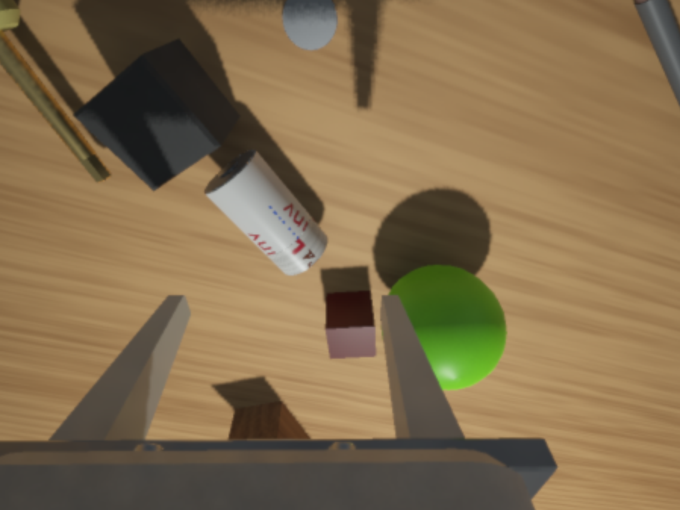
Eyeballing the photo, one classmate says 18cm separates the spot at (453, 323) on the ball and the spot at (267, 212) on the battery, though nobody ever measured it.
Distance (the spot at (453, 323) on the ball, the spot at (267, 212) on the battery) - 8.6cm
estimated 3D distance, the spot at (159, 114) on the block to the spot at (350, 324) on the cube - 12.4cm
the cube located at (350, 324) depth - 18.1cm
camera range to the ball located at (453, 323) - 14.5cm
